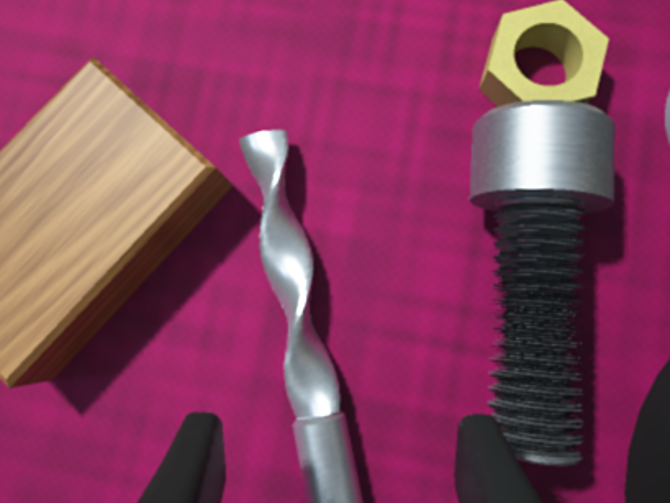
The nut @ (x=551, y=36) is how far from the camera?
15.4 cm
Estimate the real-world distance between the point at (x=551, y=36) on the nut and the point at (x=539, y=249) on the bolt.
5.9 cm
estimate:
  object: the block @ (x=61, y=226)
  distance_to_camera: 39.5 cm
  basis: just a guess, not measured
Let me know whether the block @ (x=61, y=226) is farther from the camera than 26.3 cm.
no
